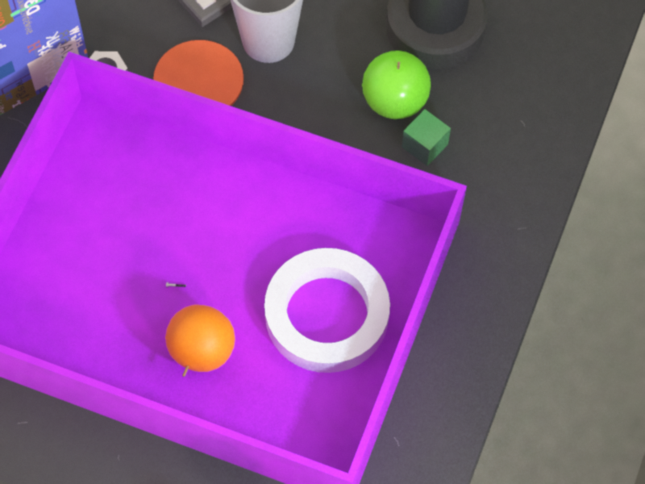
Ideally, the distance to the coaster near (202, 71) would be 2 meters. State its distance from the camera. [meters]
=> 1.54
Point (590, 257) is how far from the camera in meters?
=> 2.26
